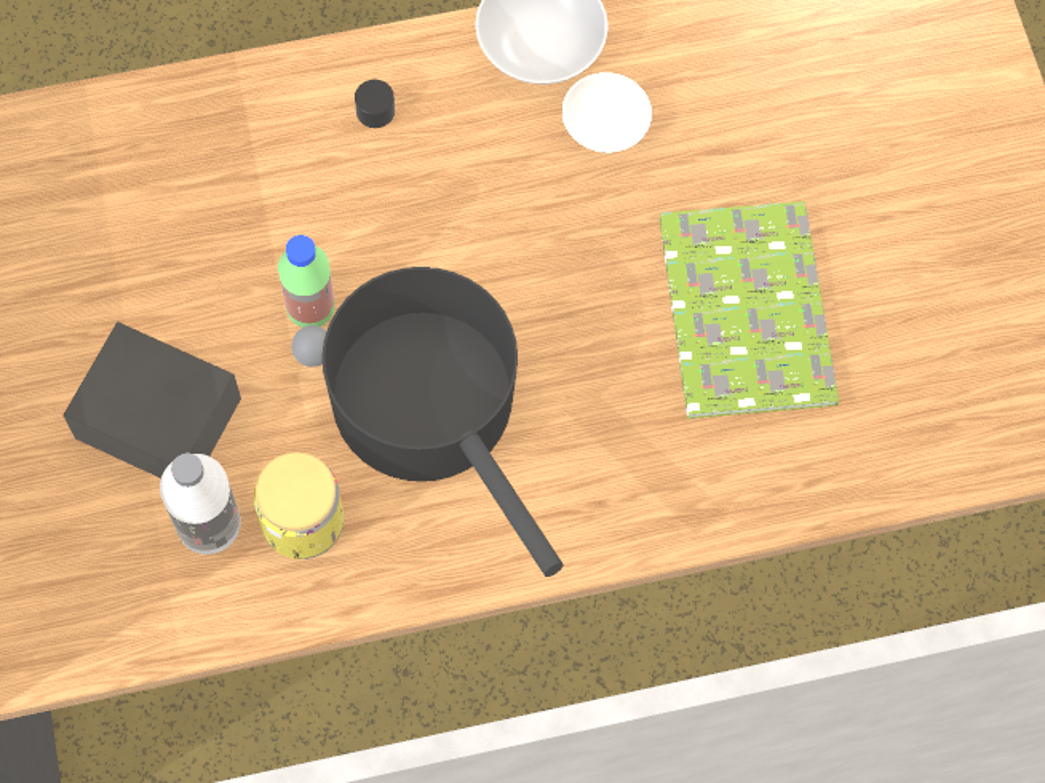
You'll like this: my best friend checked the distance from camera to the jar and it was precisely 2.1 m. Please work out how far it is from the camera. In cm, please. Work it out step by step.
Depth ≈ 210.0 cm, as given
So the depth is 210.0 cm.
